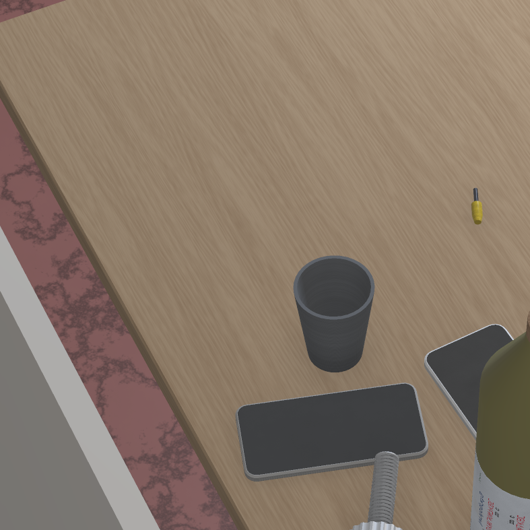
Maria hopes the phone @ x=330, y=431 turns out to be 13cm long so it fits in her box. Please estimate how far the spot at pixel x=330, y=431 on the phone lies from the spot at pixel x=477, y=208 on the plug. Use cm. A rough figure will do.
27cm
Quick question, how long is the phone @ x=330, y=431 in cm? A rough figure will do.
15cm
